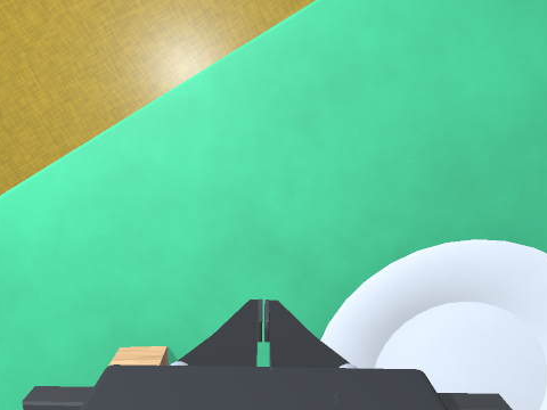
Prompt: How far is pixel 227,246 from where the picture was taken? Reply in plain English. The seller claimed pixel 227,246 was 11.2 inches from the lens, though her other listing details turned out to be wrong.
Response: 11 inches or so.

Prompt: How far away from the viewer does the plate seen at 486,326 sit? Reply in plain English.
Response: It's 11.5 inches away.

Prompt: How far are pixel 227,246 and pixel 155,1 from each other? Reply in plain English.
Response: About 40 inches, straight-line.

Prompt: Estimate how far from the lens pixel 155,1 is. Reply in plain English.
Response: 42.4 inches, roughly.

